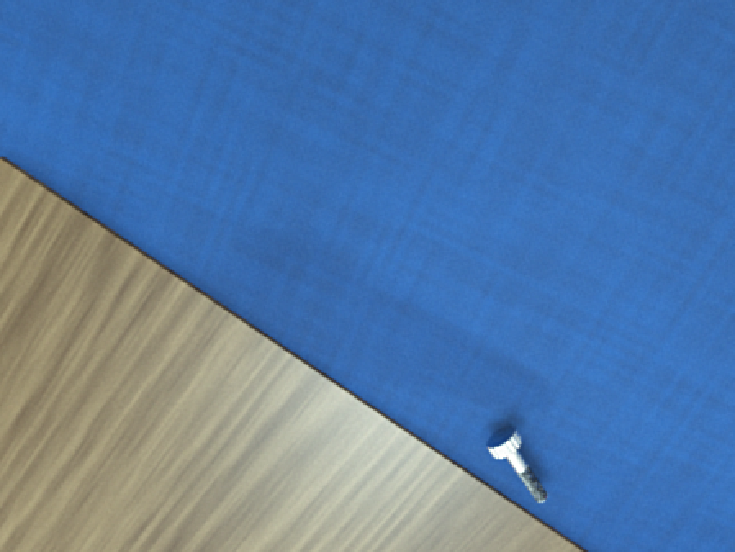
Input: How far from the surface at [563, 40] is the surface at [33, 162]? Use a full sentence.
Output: The vector from the surface at [33, 162] to the surface at [563, 40] has a length of 4.1in.
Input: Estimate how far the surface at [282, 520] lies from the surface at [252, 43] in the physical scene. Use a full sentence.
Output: A straight line from the surface at [252, 43] to the surface at [282, 520] would be 4.1in long.
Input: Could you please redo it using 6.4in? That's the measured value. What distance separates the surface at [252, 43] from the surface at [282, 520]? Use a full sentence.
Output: The direct distance between the surface at [252, 43] and the surface at [282, 520] works out to 6.4in.
